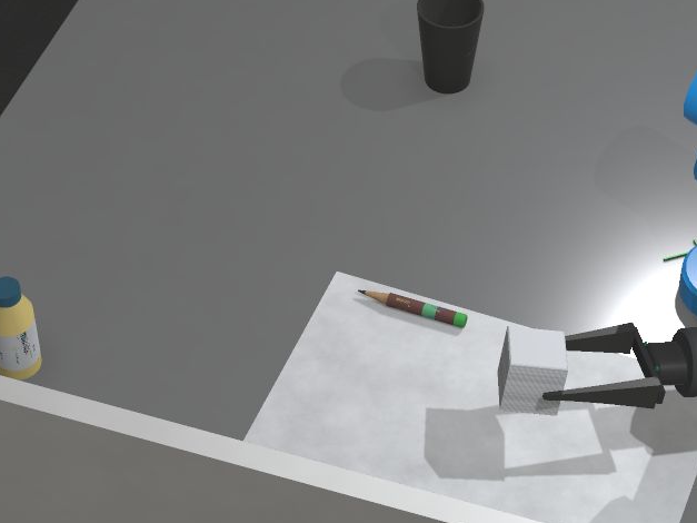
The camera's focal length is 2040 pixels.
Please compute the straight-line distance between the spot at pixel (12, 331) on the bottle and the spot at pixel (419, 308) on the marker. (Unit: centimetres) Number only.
42
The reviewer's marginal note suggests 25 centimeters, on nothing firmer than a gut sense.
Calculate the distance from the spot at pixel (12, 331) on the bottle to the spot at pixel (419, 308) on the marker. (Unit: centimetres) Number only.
42
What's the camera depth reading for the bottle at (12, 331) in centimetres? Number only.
203
